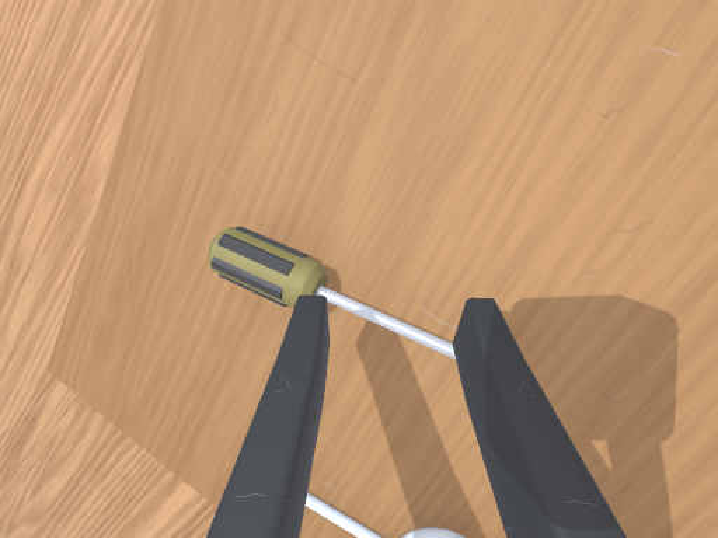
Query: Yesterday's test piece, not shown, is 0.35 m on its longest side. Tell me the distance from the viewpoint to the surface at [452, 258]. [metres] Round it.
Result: 0.13
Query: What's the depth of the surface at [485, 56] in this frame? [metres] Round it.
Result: 0.11
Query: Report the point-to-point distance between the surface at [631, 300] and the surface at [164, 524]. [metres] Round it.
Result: 0.24
